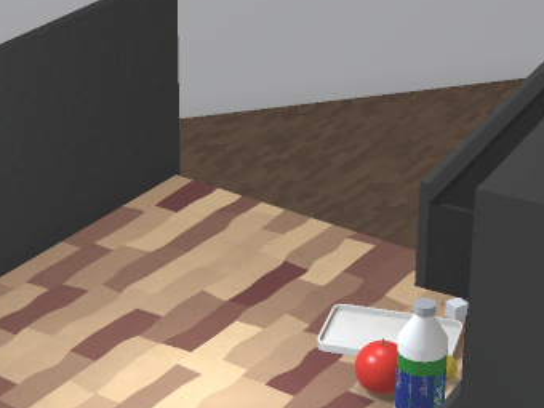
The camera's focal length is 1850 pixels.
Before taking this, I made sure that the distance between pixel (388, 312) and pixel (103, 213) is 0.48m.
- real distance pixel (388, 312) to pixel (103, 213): 0.48m.
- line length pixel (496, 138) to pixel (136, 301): 0.65m.
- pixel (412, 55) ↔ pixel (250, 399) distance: 2.95m.
